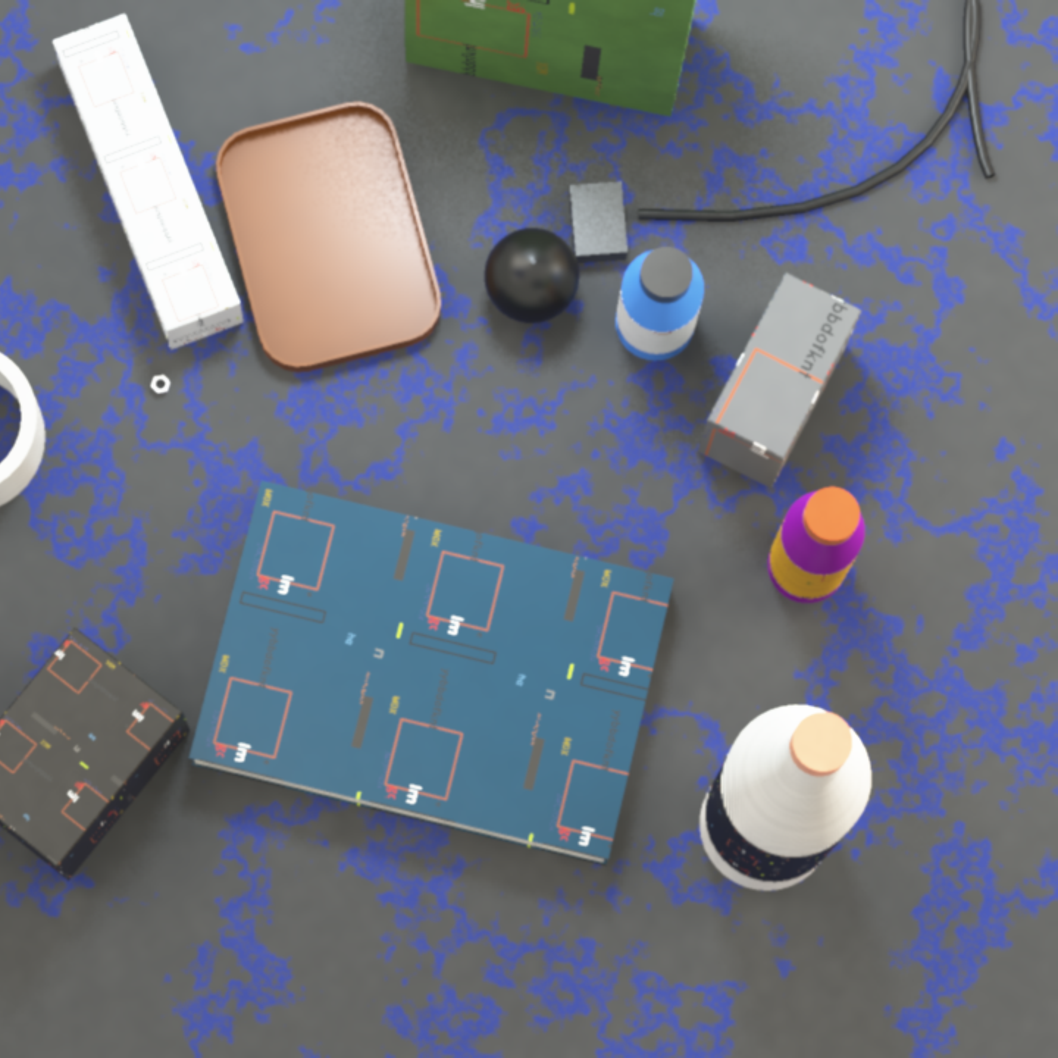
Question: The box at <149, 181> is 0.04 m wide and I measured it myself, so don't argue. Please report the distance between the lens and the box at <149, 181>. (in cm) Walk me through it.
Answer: True span = 4.0 cm, as given
Opposite edges: (112, 195), (185, 166)
Apparent span = √((185 - 112)² + (195 - 166)²) = 79 px
Focal length ≈ 3510 px
Depth = focal length · true span / apparent span = 3510 · 4.0 / 79 = 177.7 cm
